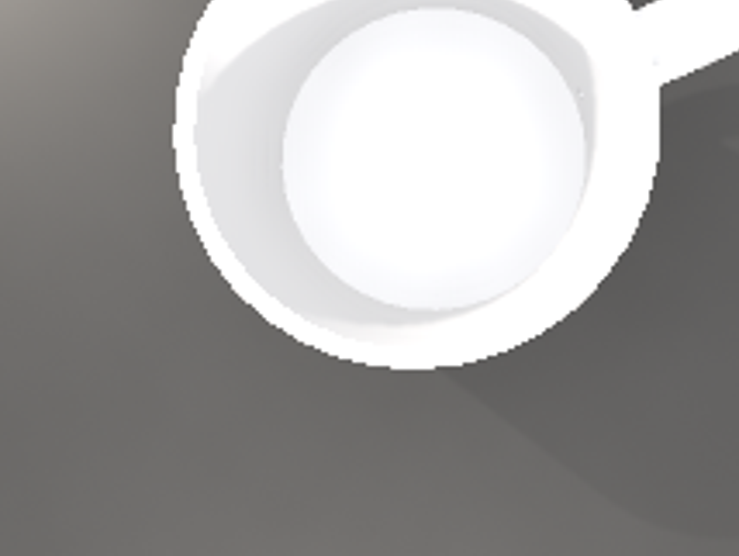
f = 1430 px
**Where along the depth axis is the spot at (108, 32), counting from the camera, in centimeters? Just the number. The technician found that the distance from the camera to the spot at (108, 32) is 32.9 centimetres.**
32.9

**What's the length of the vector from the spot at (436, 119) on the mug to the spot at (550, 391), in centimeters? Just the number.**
6.6

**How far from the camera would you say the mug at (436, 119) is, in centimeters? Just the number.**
32

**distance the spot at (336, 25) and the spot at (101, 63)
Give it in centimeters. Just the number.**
6.2

